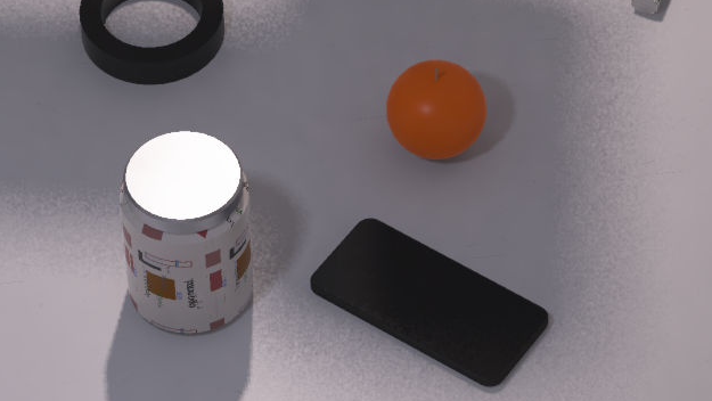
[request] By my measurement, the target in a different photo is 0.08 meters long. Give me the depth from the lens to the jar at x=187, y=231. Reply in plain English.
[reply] That's 2.26 meters.
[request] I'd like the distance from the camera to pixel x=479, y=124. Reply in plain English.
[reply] Pixel x=479, y=124 sits about 2.41 meters away.
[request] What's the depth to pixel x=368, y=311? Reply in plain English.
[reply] I'd say 2.35 meters.
